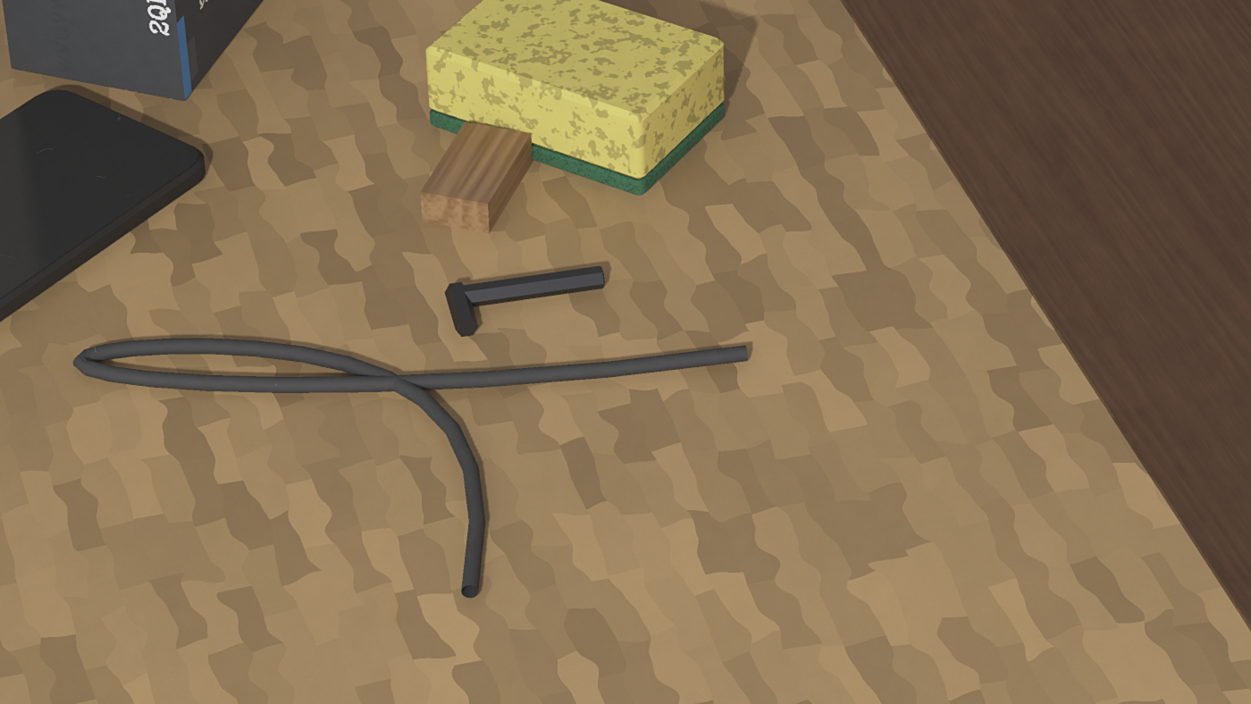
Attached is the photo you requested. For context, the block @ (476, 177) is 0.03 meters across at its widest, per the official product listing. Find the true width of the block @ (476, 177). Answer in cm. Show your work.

Physical size ≈ 3.0 cm (given)
No estimate is needed, so the answer is 3.0 cm.
